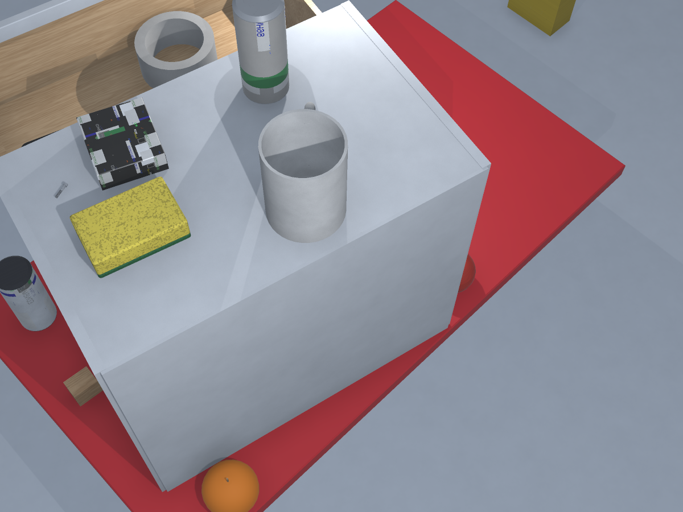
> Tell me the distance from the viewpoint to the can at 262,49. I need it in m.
about 0.934 meters
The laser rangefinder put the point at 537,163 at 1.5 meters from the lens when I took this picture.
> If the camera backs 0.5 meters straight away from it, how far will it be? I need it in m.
2 meters
